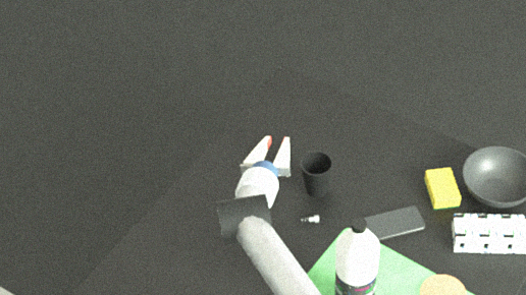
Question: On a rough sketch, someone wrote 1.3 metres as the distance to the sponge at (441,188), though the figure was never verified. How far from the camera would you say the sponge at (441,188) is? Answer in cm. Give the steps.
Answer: Actual size ≈ 7.4 cm
Edge pixels: (428, 193), (456, 184)
Apparent size = √((456 − 428)² + (193 − 184)²) = 29 px
Focal length ≈ 820 px
Distance = focal length × actual size / apparent size = 820 × 7.4 / 29 = 209.2 cm
